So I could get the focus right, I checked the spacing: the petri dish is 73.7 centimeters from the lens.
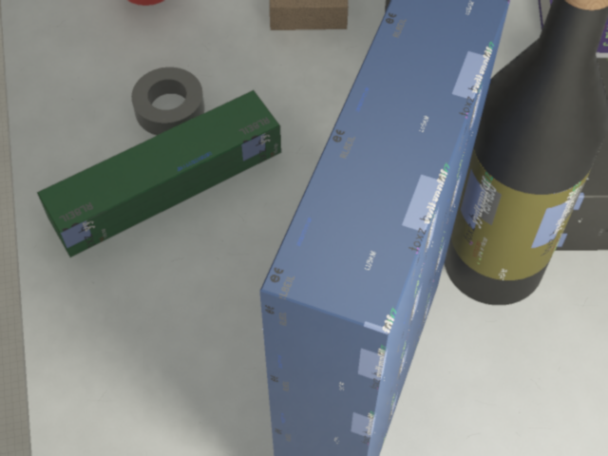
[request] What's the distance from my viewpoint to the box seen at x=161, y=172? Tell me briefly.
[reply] 73.2 centimeters from the camera.
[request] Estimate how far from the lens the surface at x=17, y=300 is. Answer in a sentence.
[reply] It's roughly 157.7 centimeters from the lens.
